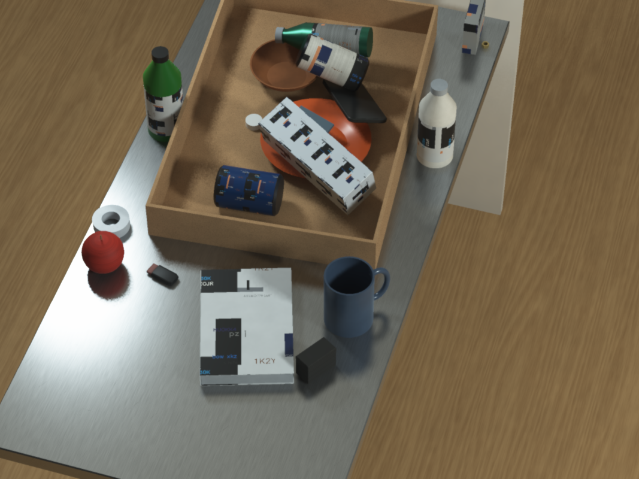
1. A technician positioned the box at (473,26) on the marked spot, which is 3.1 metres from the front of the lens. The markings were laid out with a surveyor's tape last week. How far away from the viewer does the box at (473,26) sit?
That's 3.1 metres.
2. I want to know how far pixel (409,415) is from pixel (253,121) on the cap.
It comes to 0.61 metres.
